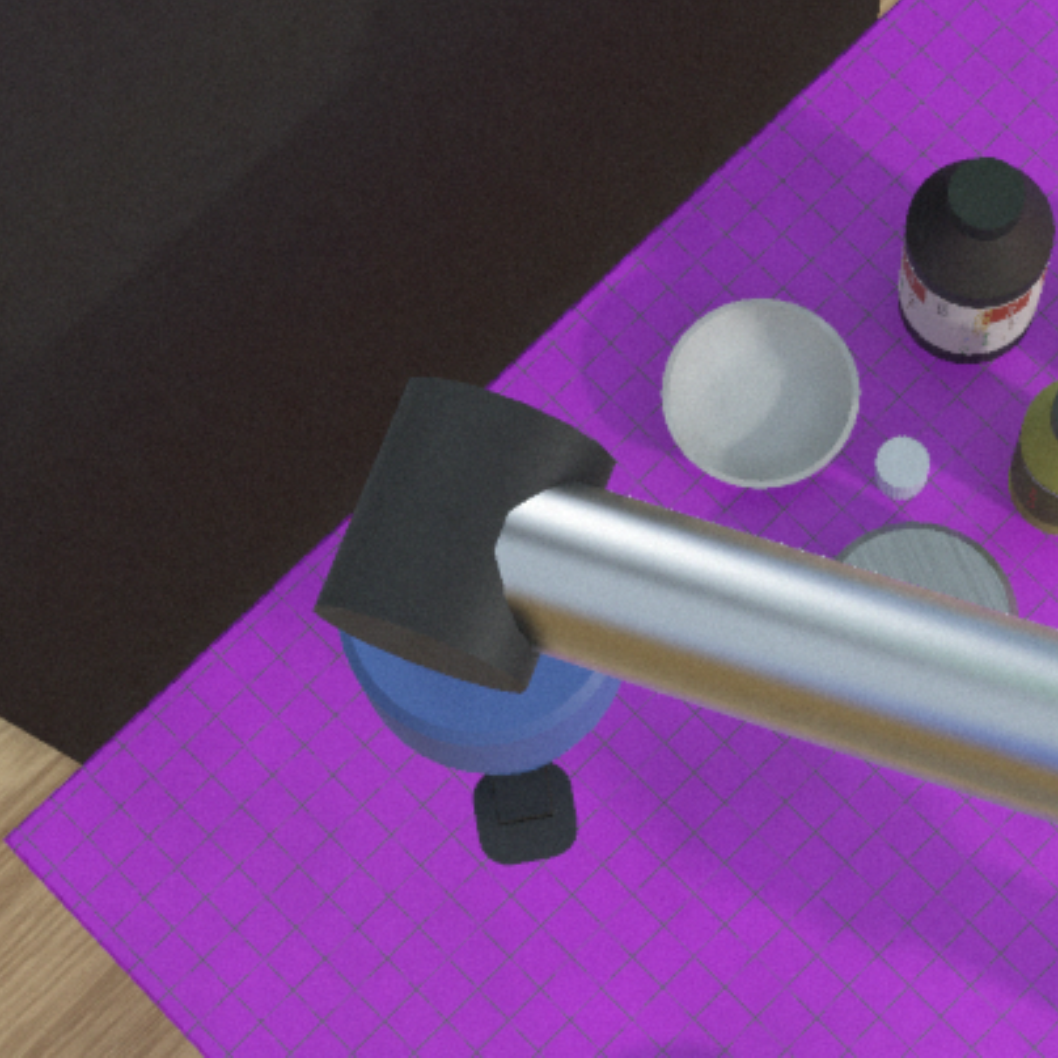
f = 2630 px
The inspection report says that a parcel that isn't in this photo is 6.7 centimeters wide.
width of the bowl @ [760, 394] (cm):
8.2
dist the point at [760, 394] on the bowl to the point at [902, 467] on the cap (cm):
7.2
